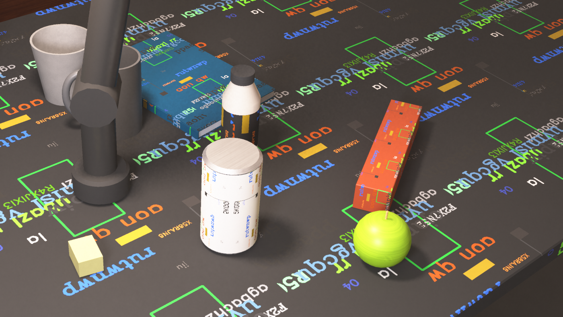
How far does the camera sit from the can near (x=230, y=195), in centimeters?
97.7 cm
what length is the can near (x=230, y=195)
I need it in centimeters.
13.3 cm
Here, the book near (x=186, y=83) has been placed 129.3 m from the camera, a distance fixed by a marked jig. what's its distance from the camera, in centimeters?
129.3 m can't be right. It looks like about 129.3 cm.
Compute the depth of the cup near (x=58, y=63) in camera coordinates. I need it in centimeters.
119.6 cm
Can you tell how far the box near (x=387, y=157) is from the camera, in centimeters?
114.4 cm
